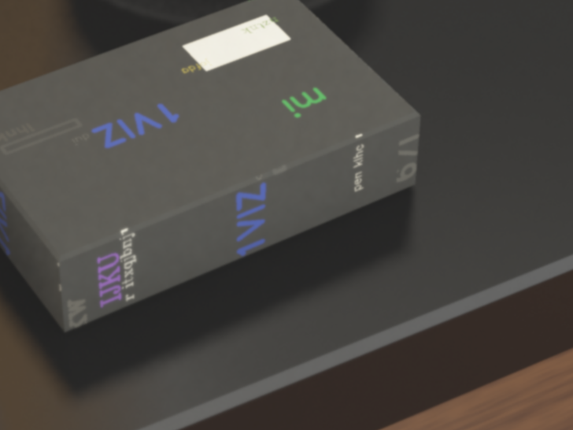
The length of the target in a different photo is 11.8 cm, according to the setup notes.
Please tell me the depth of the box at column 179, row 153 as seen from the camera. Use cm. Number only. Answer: 40.8
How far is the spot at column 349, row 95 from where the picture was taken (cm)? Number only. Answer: 42.3
